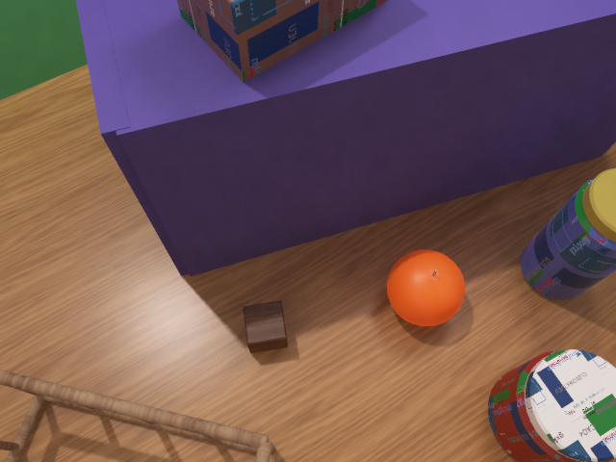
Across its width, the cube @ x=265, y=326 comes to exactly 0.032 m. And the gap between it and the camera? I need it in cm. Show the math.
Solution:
Actual span = 3.2 cm (given)
Edge pixels: (246, 330), (284, 324)
Apparent span = sqrt((284 - 246)^2 + (330 - 324)^2) = 38 px
Focal length ≈ 510 px
Depth = focal length * actual span / apparent span = 510 * 3.2 / 38 = 42.9 cm
